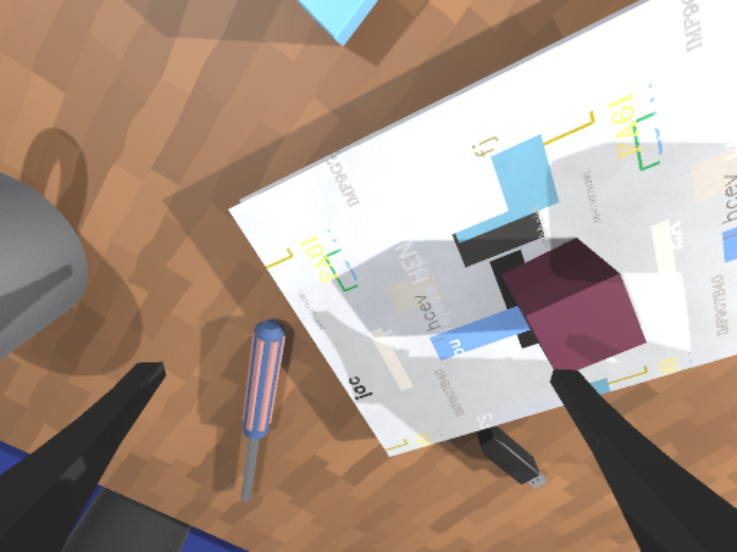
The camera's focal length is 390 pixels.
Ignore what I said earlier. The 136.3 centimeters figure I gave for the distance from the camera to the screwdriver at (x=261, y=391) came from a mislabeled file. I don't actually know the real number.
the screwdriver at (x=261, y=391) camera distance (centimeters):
20.2
